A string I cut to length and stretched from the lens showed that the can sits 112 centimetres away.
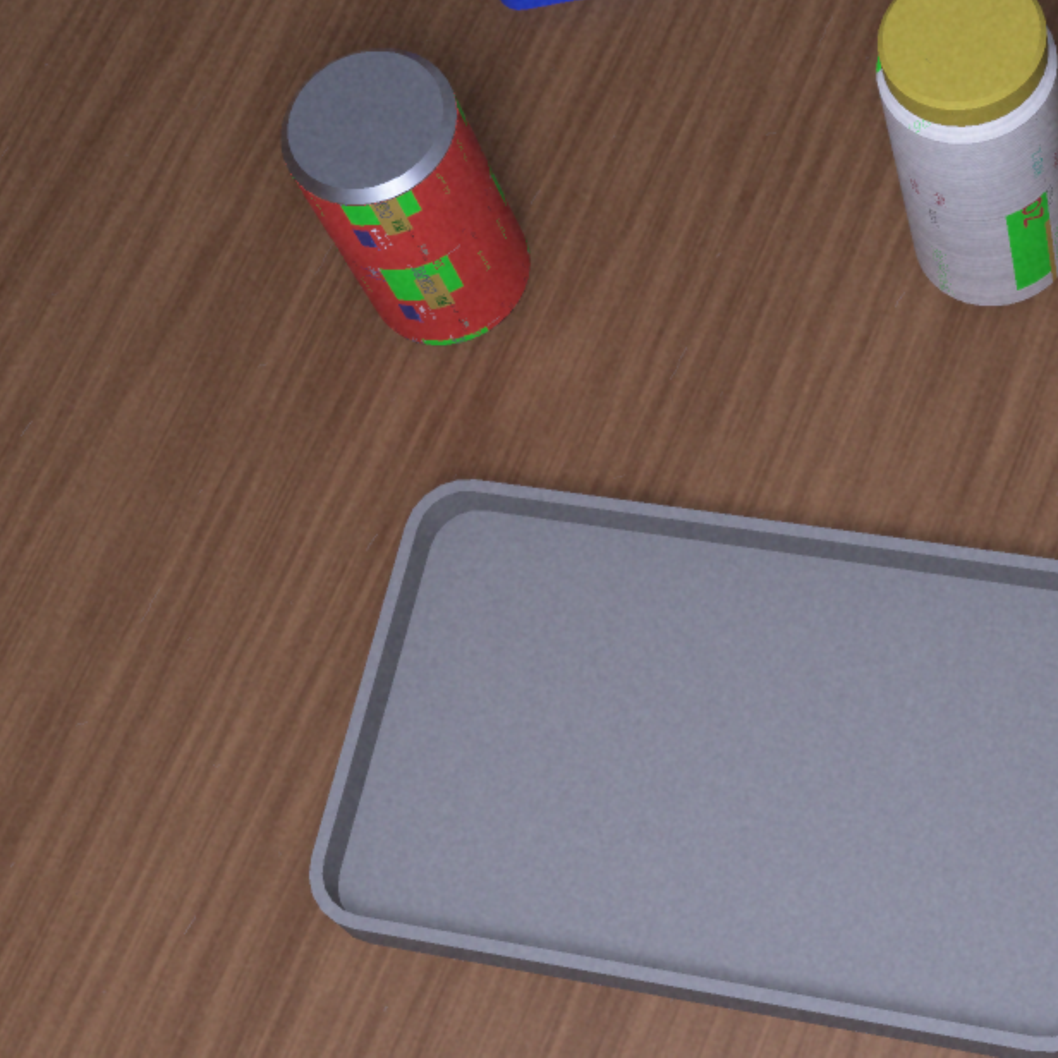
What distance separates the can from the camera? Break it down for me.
Depth = 112.0 cm (as stated)
No estimate is needed, so the answer is 112.0 cm.
